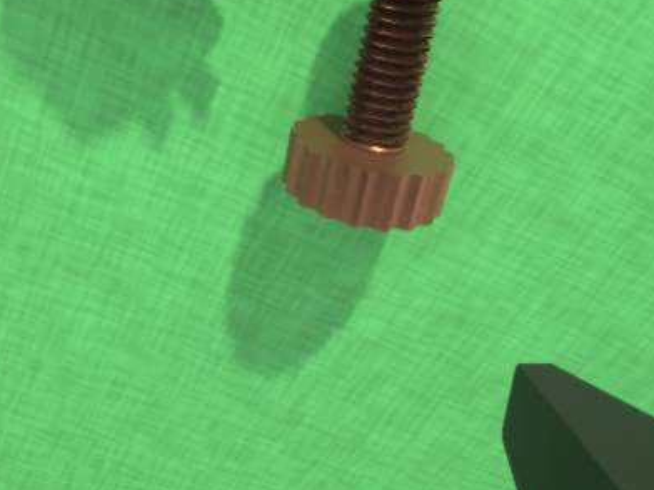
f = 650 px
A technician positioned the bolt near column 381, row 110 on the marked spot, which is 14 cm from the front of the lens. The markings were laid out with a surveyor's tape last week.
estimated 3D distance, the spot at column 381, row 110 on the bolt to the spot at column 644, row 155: 8 cm
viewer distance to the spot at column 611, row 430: 10 cm
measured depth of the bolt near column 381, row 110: 14 cm
